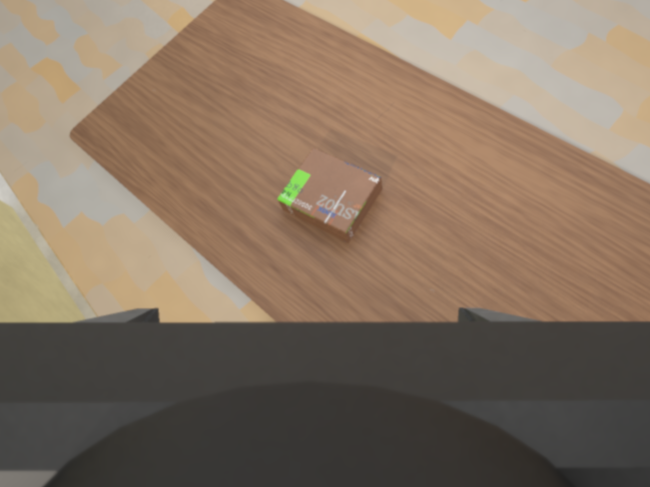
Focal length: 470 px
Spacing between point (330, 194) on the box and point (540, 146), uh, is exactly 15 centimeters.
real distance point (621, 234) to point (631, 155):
6 centimeters
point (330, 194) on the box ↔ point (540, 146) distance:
15 centimeters
